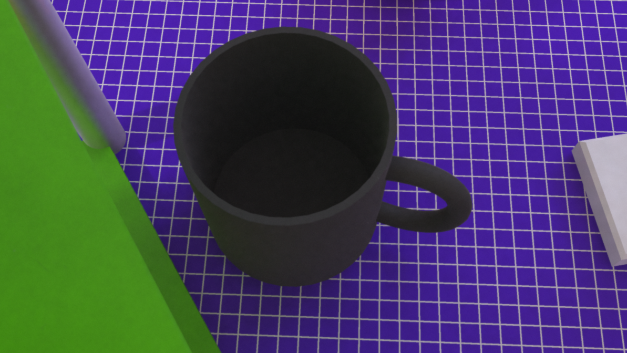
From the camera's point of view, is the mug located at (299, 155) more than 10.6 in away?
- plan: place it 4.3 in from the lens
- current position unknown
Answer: yes
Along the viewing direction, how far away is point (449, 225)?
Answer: 11.5 in
